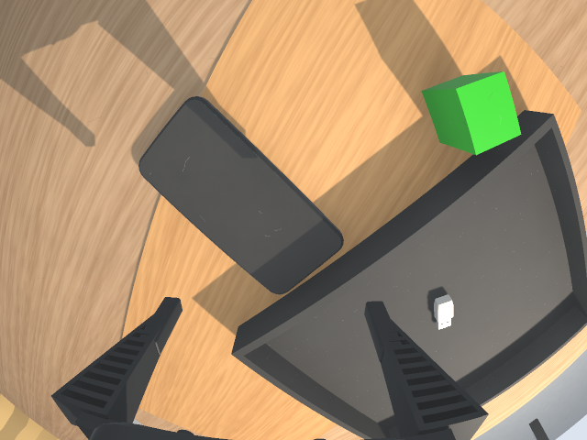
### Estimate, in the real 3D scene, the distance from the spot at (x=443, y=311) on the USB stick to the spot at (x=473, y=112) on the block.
Measured point to point, the spot at (x=443, y=311) on the USB stick and the spot at (x=473, y=112) on the block are 16.1 cm apart.

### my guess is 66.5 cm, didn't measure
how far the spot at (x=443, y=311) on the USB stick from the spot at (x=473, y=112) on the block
The vector from the spot at (x=443, y=311) on the USB stick to the spot at (x=473, y=112) on the block has a length of 16.1 cm.

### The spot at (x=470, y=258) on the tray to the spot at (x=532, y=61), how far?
Taking depth into account, the spot at (x=470, y=258) on the tray and the spot at (x=532, y=61) are 16.6 cm apart.

